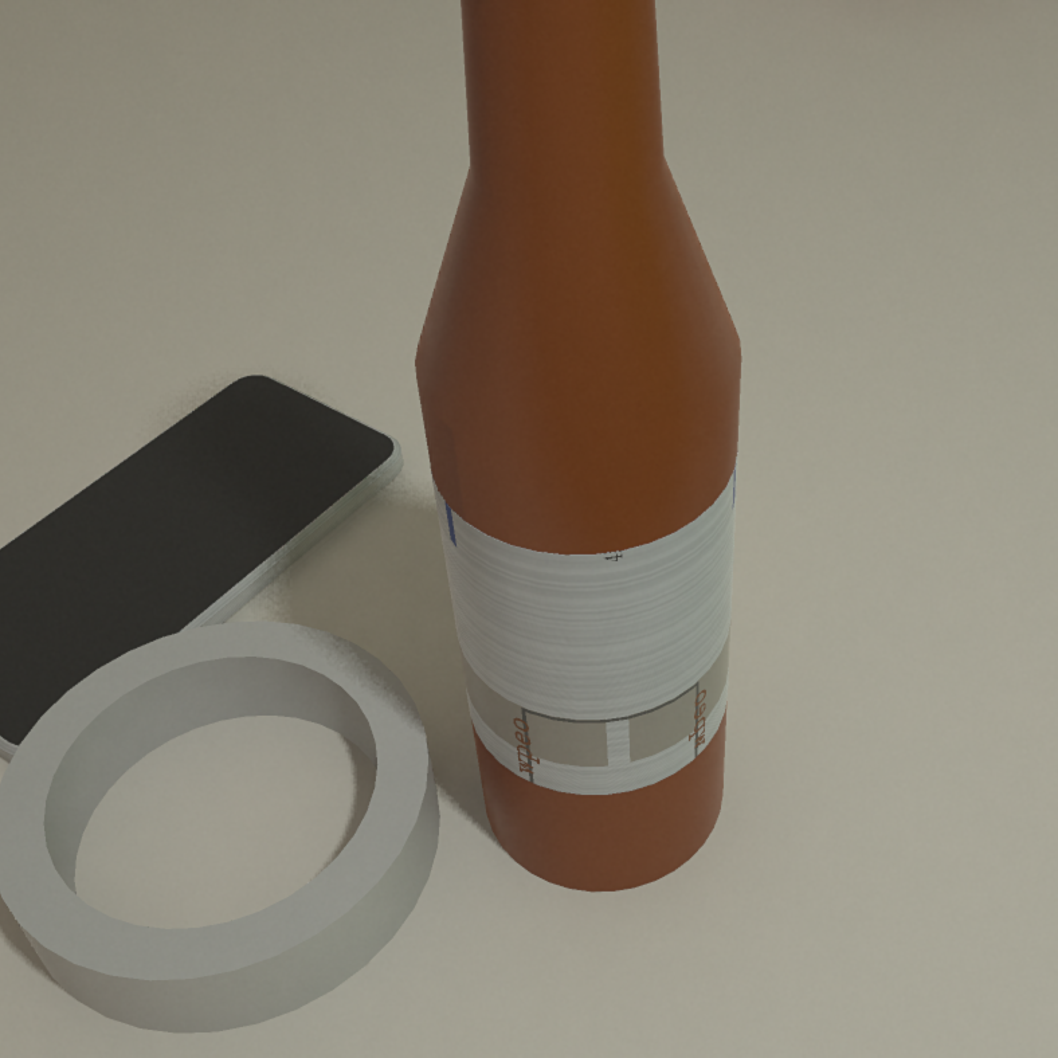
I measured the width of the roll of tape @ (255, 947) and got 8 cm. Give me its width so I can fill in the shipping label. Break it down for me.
Real size = 8.0 cm (given)
There's nothing to calculate: the width is 8.0 cm.
